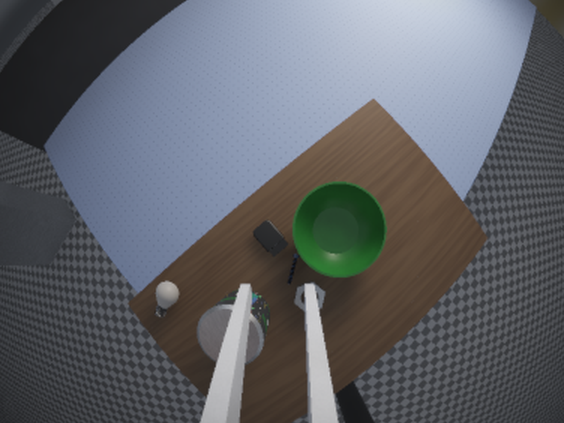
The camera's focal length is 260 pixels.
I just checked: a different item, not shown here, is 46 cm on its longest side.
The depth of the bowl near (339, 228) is 37 cm.
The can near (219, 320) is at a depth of 25.6 cm.
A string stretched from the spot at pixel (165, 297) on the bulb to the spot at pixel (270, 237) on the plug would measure 17.4 cm.
